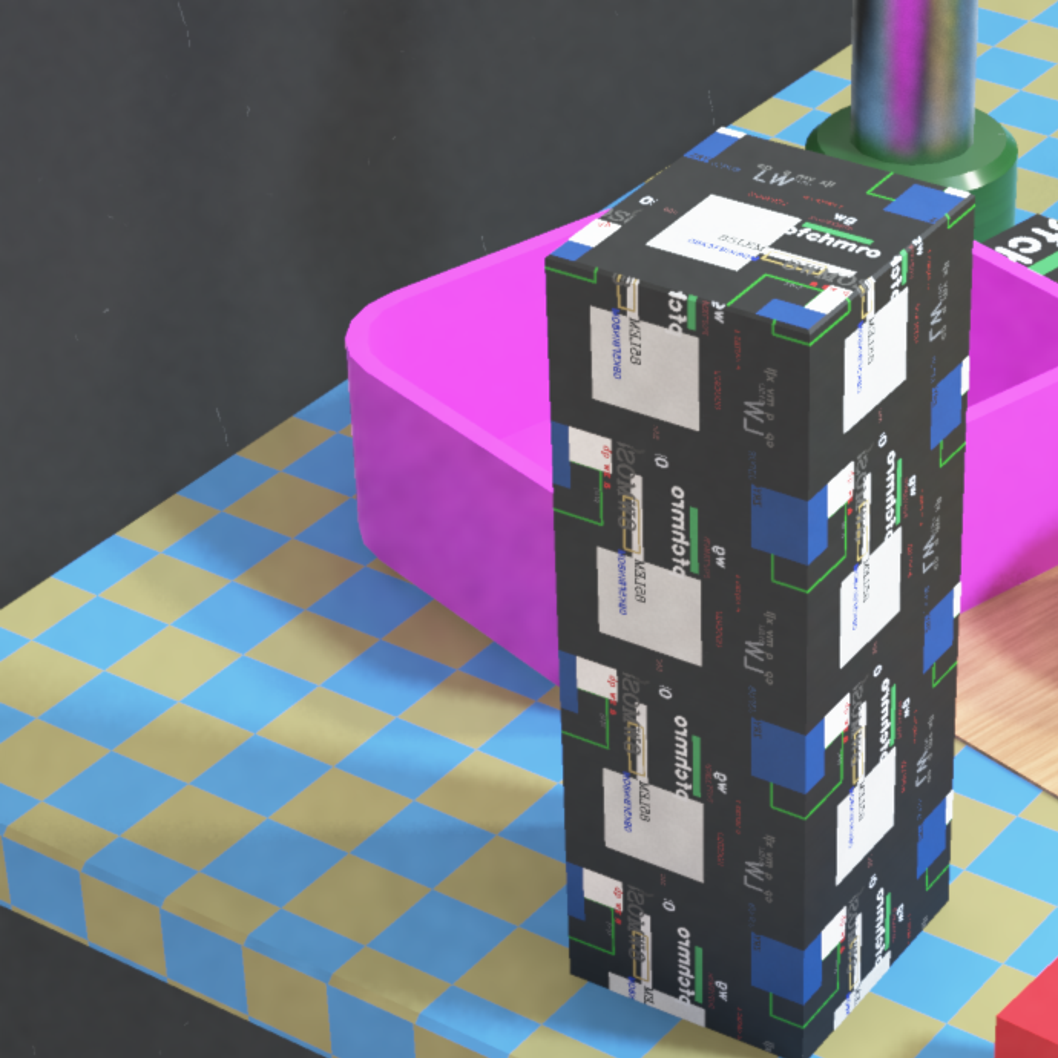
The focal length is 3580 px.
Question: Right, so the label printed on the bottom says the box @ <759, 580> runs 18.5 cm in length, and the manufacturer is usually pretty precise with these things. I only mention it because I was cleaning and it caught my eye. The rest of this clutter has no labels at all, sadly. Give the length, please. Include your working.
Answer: True span = 18.5 cm (your figure)
No estimate is needed, so the answer is 18.5 cm.
